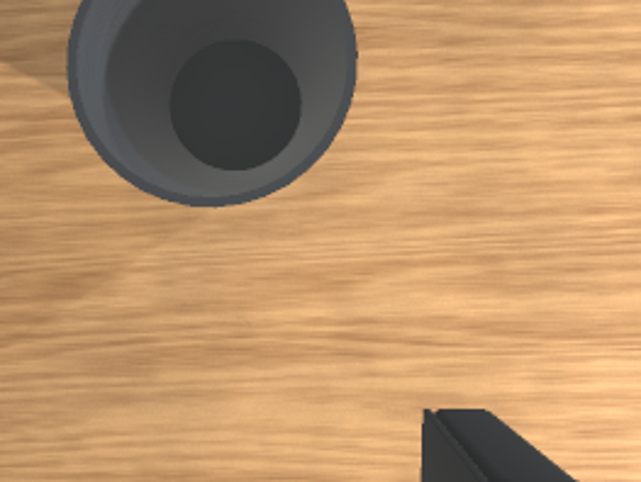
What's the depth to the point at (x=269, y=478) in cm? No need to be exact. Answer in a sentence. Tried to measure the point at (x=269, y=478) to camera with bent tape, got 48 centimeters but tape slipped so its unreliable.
The z-distance from the camera to the point at (x=269, y=478) is 39 centimeters.
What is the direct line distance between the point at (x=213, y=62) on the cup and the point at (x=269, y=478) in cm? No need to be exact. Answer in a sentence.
The segment joining the point at (x=213, y=62) on the cup and the point at (x=269, y=478) has a length of 17 centimeters.
